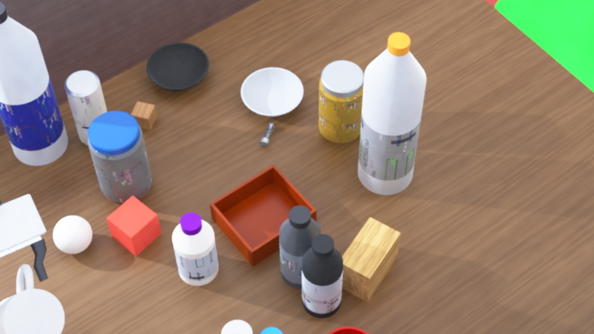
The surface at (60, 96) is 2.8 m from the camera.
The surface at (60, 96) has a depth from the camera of 2.8 m.
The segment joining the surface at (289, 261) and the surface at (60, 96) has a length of 1.1 m.
